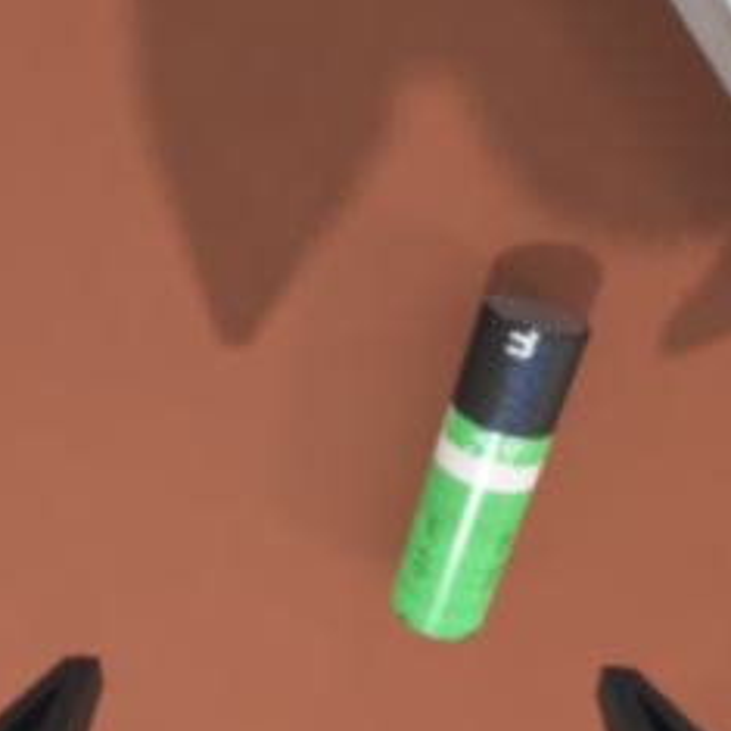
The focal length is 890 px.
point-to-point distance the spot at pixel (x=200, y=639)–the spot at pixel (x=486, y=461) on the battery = 9 cm
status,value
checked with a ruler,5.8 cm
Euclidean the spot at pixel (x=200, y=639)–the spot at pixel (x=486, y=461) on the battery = 5.8 cm
